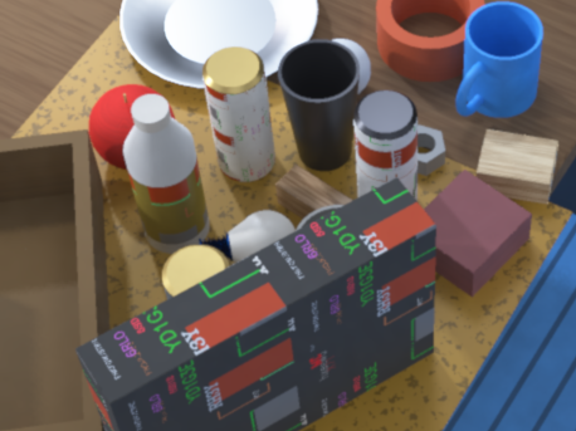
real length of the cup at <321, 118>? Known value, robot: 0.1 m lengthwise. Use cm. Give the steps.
True size = 10.0 cm (your figure)
So the length is 10.0 cm.
